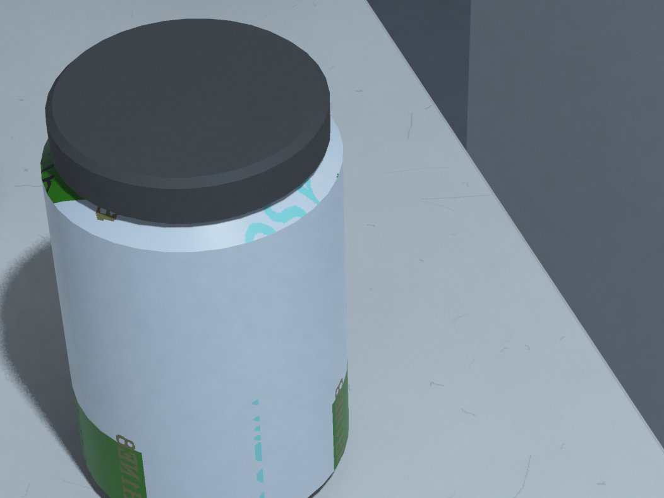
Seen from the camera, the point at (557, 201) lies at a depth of 125.4 centimetres.
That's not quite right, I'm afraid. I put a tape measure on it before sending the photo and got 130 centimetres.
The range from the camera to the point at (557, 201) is 130 centimetres.
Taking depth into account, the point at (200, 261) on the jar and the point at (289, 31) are 29.5 centimetres apart.
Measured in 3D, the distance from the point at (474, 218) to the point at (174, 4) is 18.5 centimetres.
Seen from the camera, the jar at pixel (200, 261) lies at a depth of 52 centimetres.
